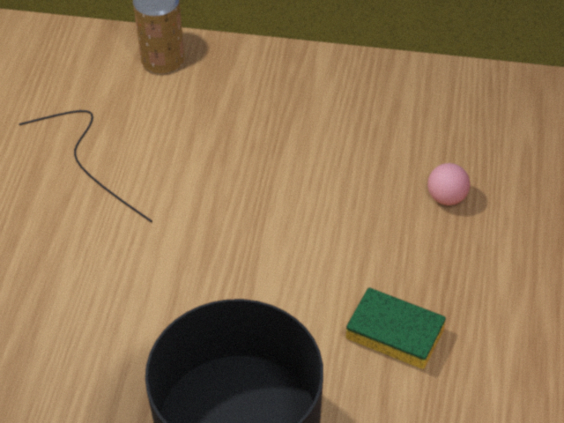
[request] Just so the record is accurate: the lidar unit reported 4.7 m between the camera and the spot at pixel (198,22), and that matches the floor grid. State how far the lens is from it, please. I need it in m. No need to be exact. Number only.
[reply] 4.7
